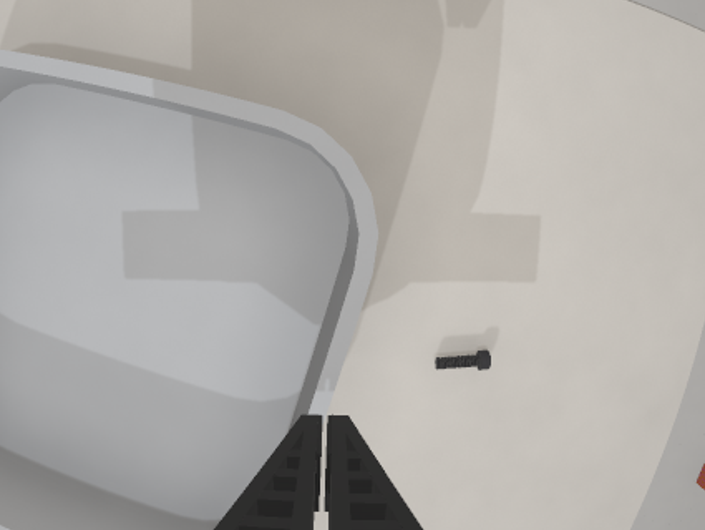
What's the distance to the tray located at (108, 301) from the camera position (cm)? Around 18.3 cm
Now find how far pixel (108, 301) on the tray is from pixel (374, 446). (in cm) Around 12.1 cm
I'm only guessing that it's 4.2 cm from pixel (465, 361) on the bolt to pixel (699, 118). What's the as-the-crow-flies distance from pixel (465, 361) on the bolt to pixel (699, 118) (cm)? Around 15.1 cm
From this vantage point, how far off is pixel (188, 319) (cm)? Around 18.6 cm
